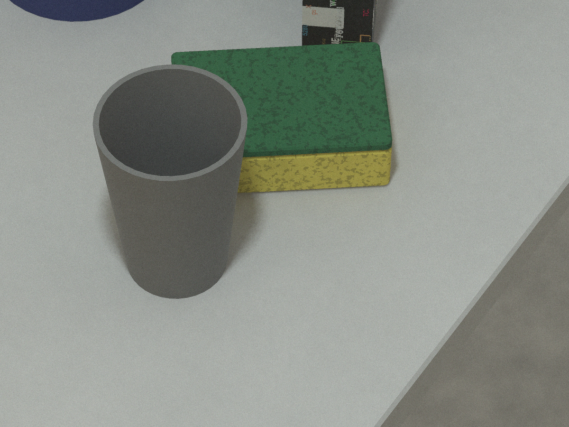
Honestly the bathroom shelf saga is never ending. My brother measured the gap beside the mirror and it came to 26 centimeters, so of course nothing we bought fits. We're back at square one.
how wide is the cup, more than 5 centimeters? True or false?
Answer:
True
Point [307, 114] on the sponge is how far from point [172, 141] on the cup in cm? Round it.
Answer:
Approximately 8 centimeters
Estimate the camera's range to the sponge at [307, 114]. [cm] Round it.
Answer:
Approximately 125 centimeters
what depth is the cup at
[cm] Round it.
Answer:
Approximately 121 centimeters
